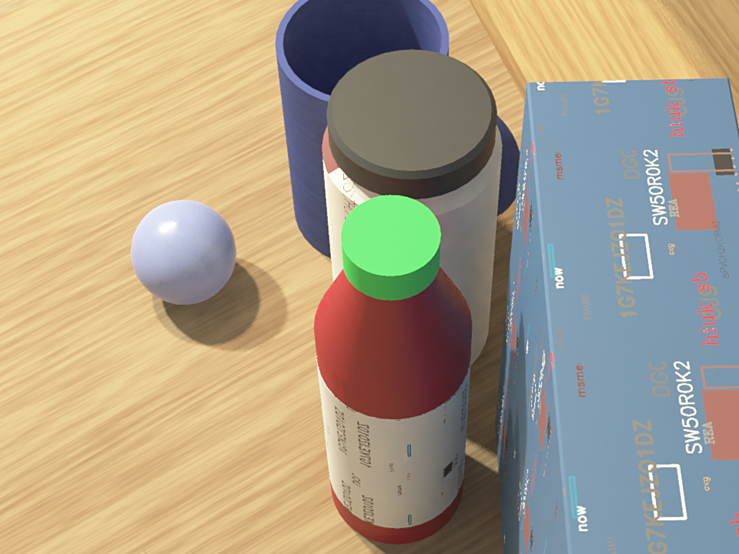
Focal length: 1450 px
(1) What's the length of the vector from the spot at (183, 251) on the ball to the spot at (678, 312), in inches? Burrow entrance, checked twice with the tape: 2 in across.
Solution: 10.6
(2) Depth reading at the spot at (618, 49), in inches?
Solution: 26.8
